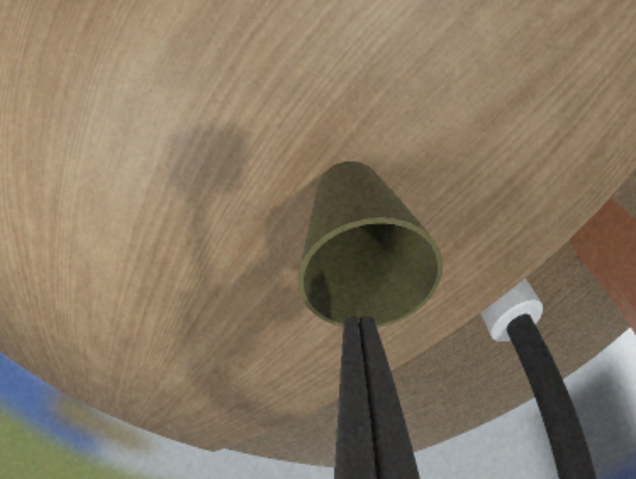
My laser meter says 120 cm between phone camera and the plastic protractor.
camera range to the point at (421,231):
13.2 cm.
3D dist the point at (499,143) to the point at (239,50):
22.3 cm.
